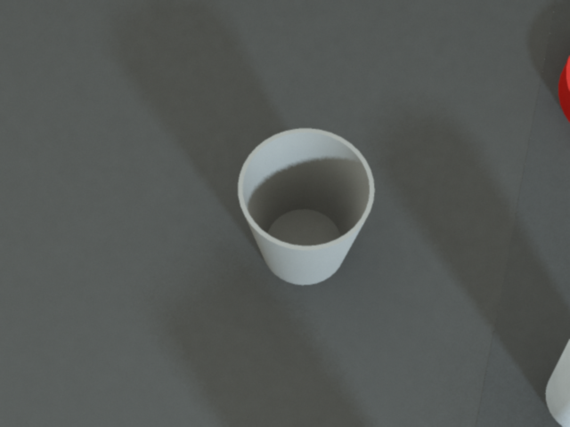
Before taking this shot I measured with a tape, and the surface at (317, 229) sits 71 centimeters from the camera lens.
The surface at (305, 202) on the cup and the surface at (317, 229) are 2.1 centimeters apart.
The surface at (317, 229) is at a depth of 71 centimeters.
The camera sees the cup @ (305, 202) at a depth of 70.9 centimeters.
